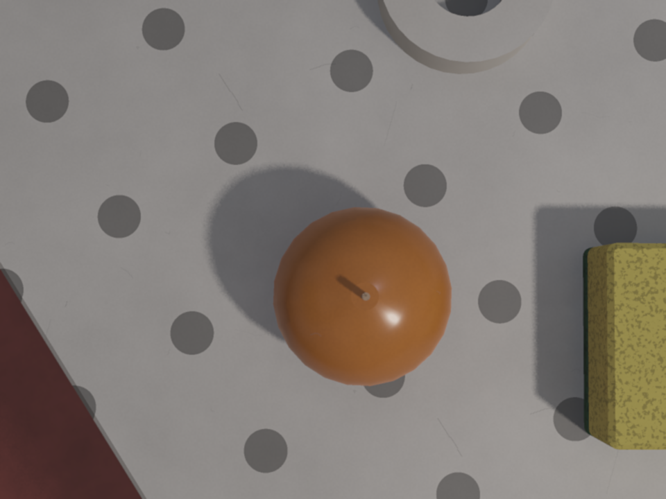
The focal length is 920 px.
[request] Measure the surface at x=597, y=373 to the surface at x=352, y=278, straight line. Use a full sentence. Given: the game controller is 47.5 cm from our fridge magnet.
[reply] Going straight from the surface at x=597, y=373 to the surface at x=352, y=278 covers 10.4 cm.
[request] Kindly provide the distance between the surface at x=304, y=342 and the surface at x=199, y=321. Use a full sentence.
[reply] Going straight from the surface at x=304, y=342 to the surface at x=199, y=321 covers 6.4 cm.
